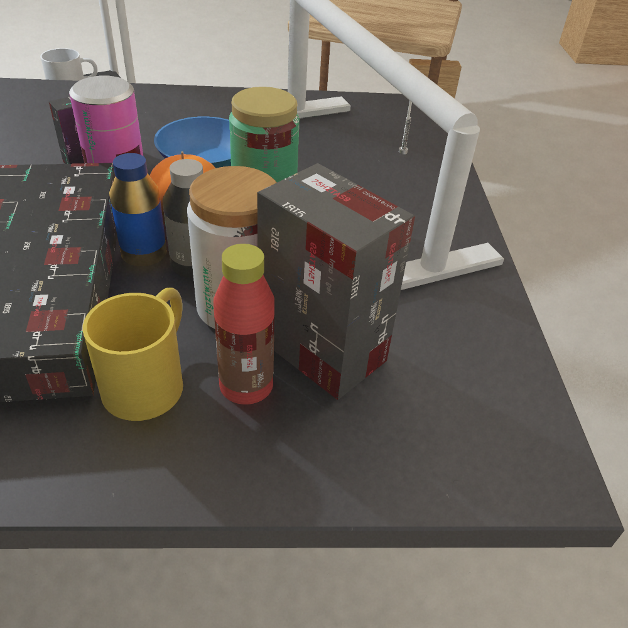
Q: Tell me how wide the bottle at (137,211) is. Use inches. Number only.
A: 1.8
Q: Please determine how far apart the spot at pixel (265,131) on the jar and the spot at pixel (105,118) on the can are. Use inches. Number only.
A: 6.6
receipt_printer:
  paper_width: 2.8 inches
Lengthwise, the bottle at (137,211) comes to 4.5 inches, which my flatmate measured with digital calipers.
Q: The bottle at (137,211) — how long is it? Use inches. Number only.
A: 4.5
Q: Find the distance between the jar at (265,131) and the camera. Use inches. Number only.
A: 26
